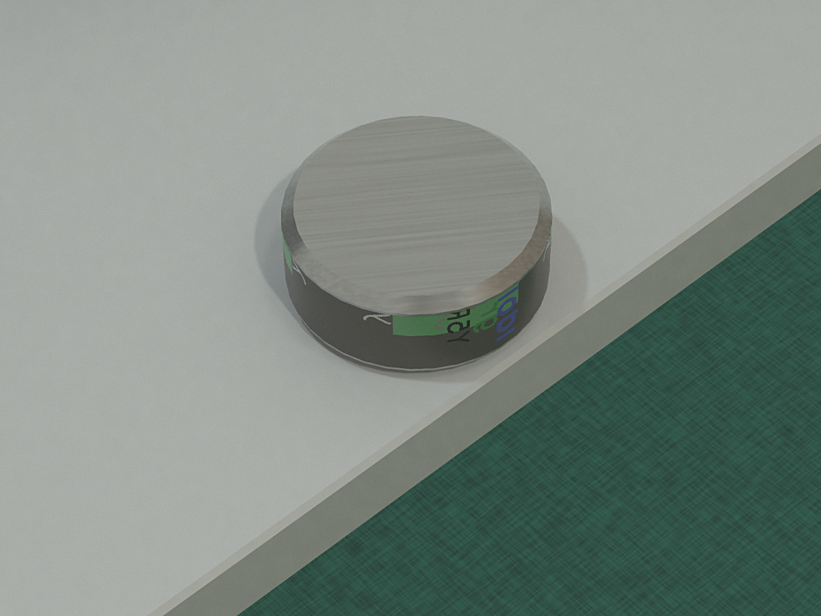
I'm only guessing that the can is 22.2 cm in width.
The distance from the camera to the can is 71 cm.
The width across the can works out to 8.3 cm.
